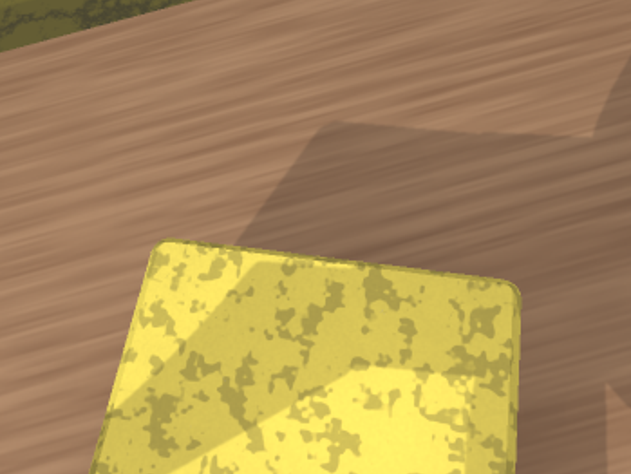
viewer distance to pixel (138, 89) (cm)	20.3
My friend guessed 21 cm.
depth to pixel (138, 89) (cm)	20.3
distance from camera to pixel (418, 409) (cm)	11.8
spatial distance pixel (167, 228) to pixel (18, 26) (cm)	134.7
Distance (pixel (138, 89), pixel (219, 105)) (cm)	2.7
